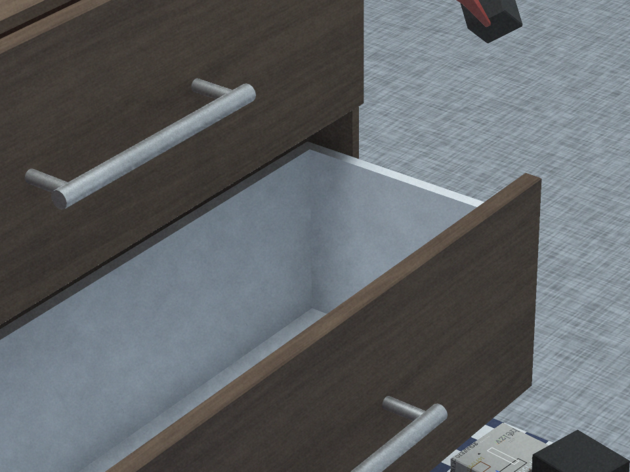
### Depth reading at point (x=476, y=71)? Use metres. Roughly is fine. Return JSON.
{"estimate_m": 4.11}

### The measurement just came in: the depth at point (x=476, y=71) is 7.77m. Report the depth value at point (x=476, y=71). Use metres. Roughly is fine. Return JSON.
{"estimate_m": 7.77}

